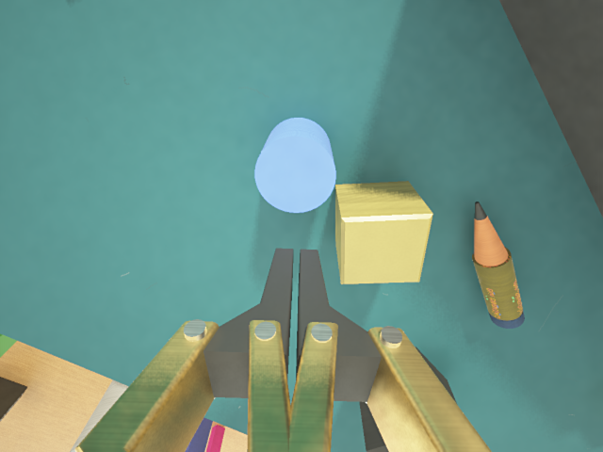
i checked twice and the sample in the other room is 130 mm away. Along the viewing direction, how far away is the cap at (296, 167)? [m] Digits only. 0.1
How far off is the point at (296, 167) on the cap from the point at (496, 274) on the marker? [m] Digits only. 0.116
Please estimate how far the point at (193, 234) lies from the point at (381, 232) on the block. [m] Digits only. 0.099
